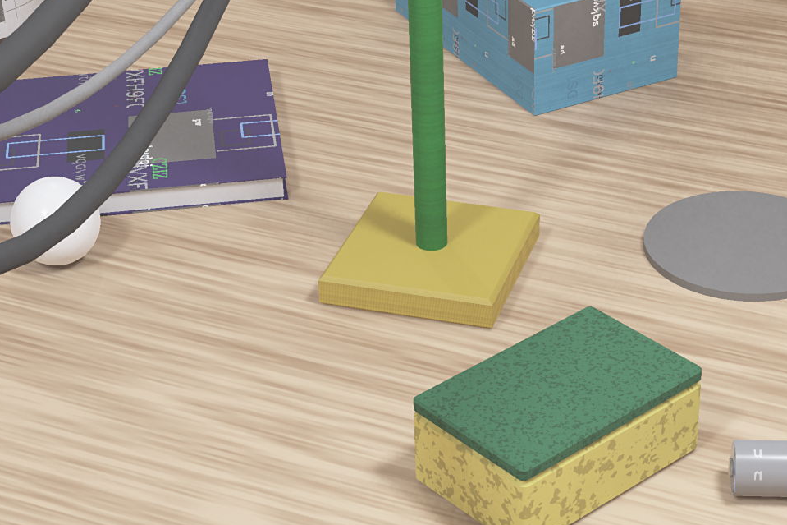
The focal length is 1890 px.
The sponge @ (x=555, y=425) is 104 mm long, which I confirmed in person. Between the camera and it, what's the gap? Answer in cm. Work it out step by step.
Physical span = 10.4 cm (as stated)
Endpoints: (437, 493), (673, 351)
Apparent span = sqrt((673 - 437)^2 + (493 - 351)^2) = 275 px
Depth = focal length * physical span / apparent span = 1890 * 10.4 / 275 = 71.5 cm
